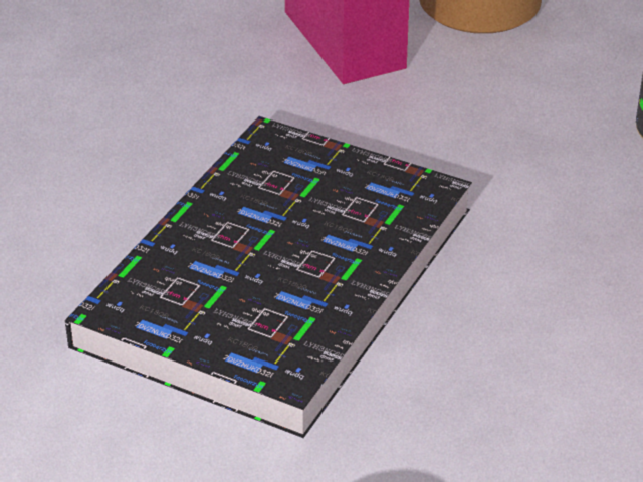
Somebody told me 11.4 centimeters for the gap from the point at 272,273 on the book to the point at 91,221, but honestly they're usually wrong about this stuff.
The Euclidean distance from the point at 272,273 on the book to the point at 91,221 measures 13.9 centimeters.
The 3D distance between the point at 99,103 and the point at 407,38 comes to 21.4 centimeters.
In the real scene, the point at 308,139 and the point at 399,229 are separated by 10.6 centimeters, point to point.
